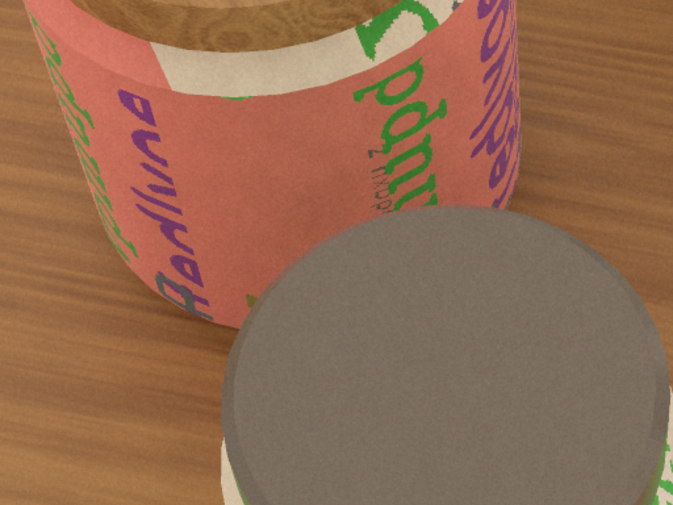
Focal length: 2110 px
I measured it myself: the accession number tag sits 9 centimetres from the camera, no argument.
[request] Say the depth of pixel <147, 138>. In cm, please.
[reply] 36 centimetres
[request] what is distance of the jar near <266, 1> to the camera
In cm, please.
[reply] 33 centimetres
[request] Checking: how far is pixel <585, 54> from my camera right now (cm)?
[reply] 44 centimetres
